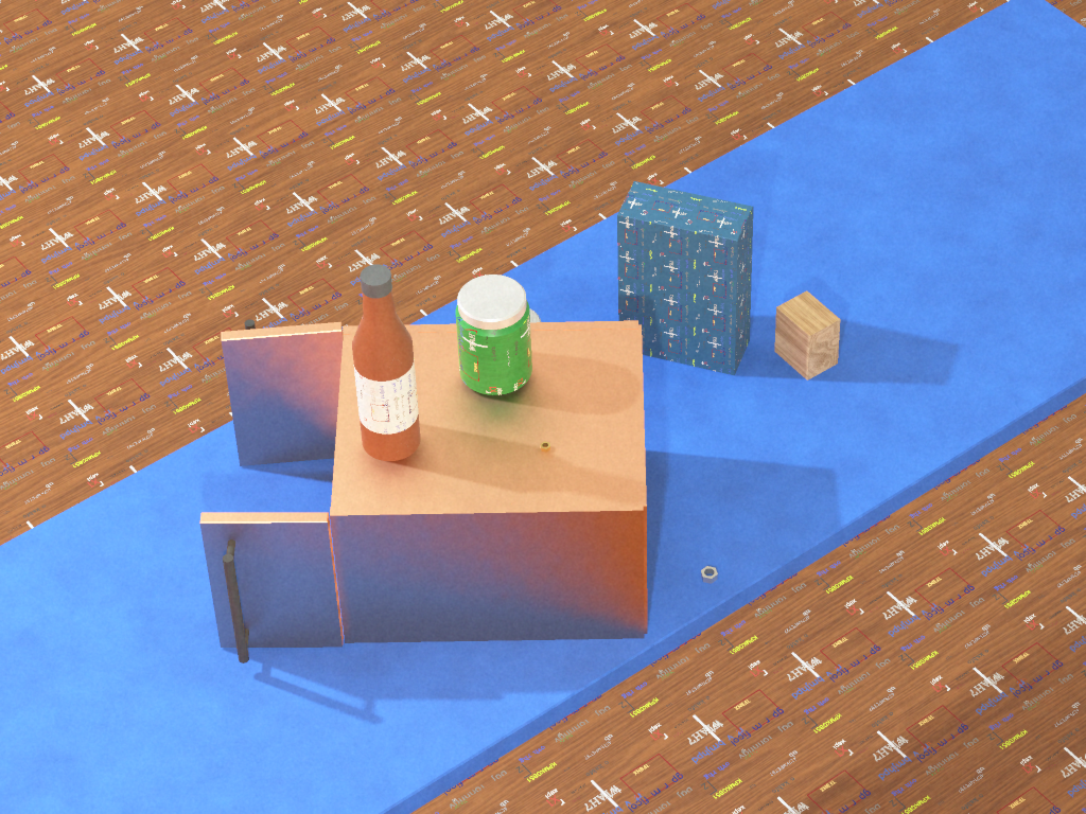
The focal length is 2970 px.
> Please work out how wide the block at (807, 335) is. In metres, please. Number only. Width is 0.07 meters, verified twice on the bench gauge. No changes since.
0.07
